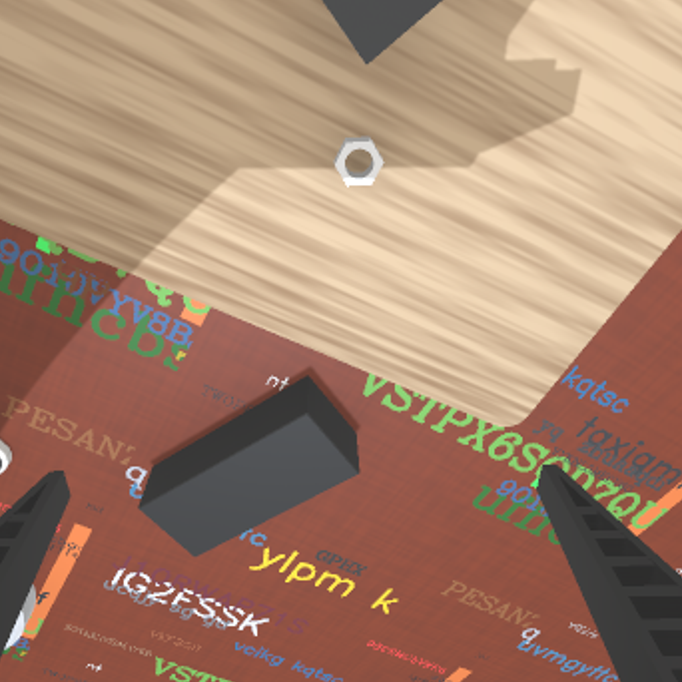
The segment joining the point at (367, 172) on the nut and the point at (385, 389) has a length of 10.5cm.
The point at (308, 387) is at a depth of 27.4cm.
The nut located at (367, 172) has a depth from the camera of 23.4cm.
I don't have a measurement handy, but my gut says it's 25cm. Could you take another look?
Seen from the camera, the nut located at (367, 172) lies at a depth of 23.4cm.
